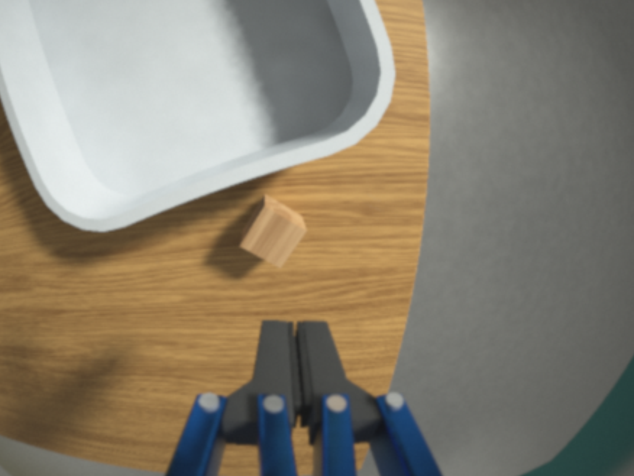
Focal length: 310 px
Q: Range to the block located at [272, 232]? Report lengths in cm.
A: 19 cm
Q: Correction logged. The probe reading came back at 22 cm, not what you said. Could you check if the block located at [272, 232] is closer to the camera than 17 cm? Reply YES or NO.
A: NO
